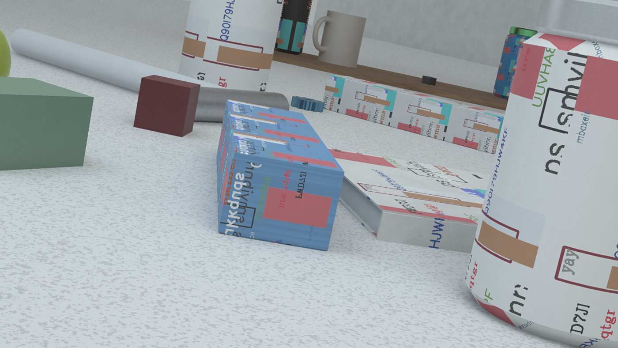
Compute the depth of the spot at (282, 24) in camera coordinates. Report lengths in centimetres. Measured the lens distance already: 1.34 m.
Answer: 134 cm
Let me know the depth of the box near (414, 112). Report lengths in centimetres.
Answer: 70.4 cm
